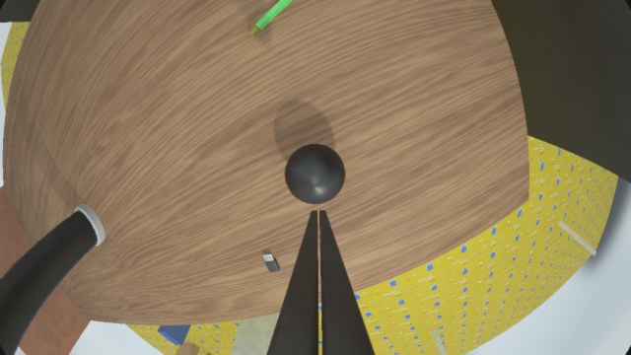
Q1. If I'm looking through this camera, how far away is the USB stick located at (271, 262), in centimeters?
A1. 27.8

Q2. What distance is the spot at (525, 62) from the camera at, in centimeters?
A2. 29

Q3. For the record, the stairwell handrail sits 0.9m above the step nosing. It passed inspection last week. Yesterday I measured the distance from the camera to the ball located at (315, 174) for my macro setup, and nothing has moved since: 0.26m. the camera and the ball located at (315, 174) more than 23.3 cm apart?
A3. Yep

